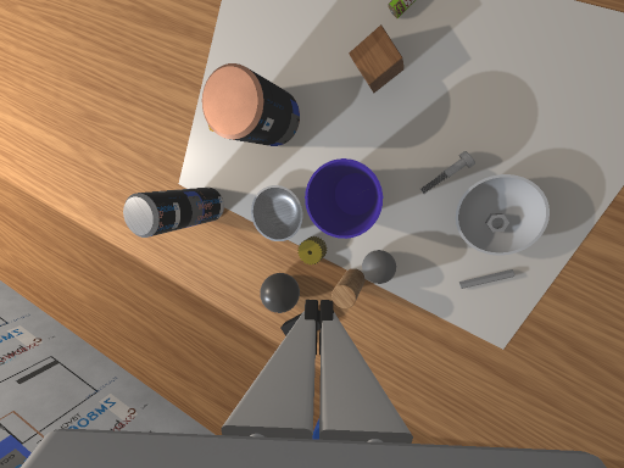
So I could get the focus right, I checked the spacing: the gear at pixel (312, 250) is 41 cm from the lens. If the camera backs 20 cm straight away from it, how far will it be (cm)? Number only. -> 61
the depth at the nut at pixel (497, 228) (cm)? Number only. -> 34.3
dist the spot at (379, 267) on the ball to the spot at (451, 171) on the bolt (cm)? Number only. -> 13.8
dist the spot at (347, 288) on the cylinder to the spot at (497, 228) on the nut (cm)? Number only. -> 18.4
